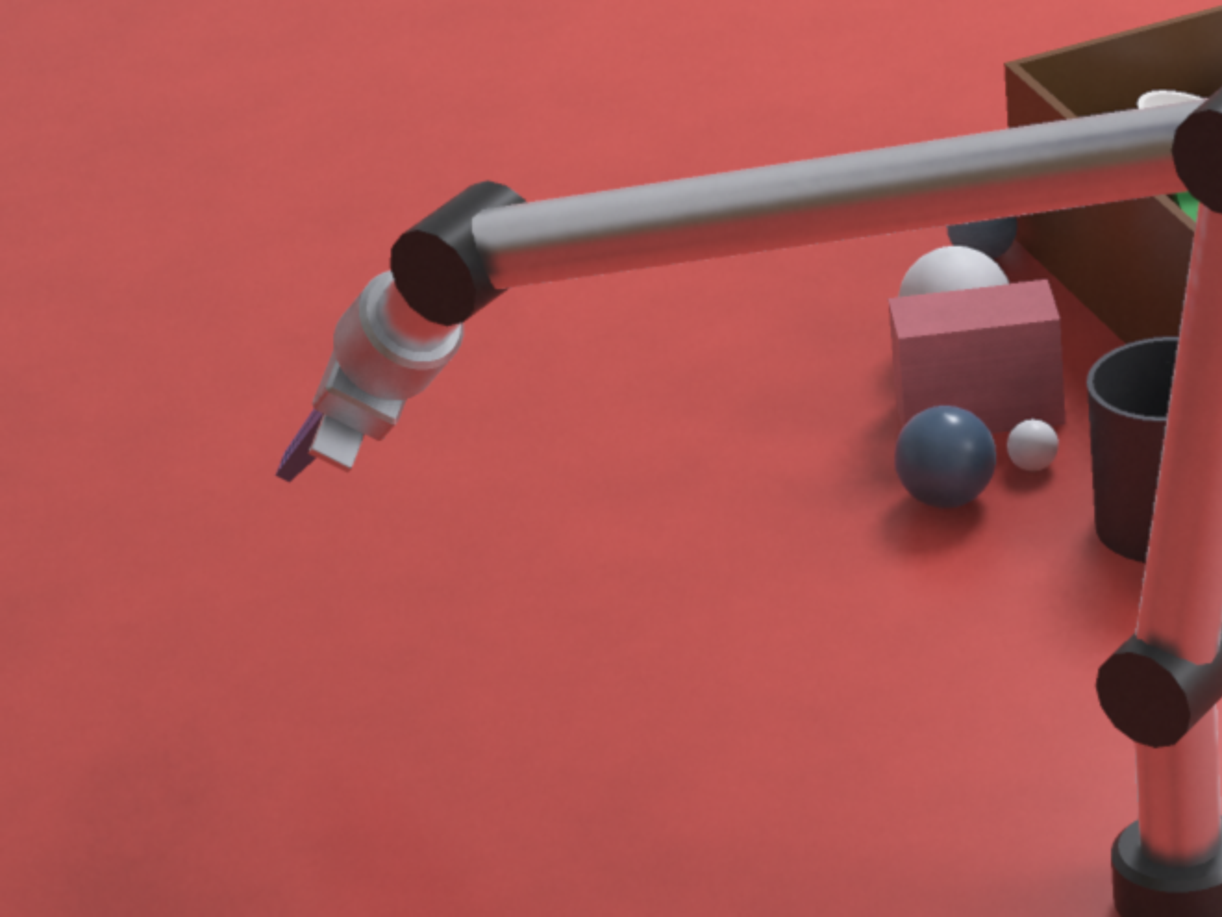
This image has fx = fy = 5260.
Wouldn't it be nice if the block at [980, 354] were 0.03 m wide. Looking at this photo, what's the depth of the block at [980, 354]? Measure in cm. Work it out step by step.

Actual span ≈ 9.4 cm
Endpoints: (894, 370), (1060, 351)
Span in the image = √((1060 − 894)² + (370 − 351)²) = 167 px
Distance from the camera = focal length × actual span / span in the image = 5260 × 9.4 / 167 = 296.1 cm
